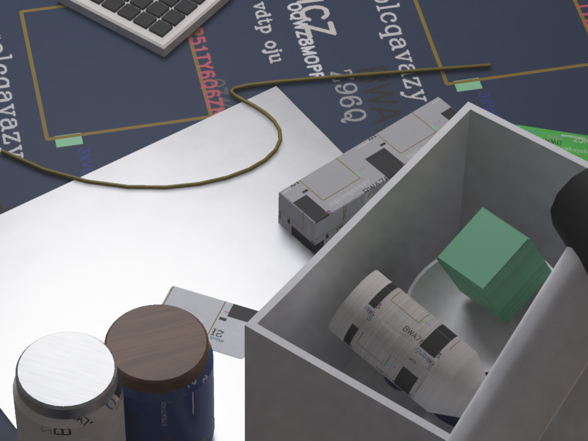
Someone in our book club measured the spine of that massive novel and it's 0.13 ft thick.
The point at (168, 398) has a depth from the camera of 6 ft.
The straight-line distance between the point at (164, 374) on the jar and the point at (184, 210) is 1 ft.
